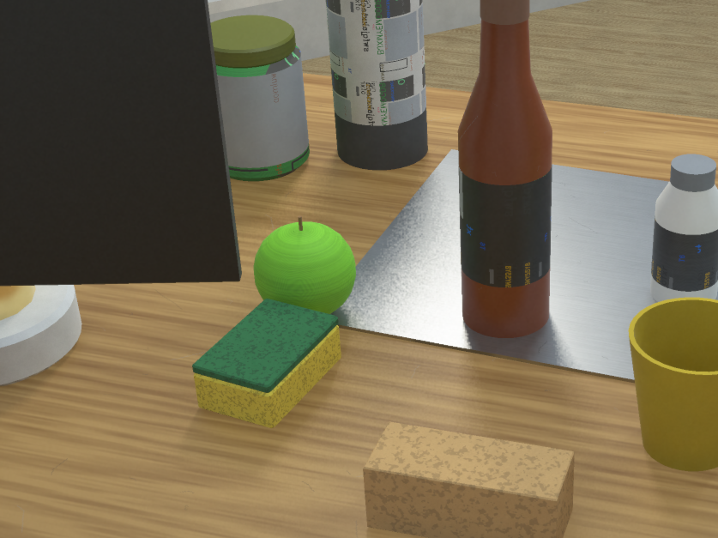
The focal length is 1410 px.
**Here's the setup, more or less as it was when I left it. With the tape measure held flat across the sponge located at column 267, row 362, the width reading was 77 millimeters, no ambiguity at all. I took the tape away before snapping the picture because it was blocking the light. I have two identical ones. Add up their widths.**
154 millimeters.

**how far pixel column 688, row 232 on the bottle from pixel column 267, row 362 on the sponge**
348 millimeters.

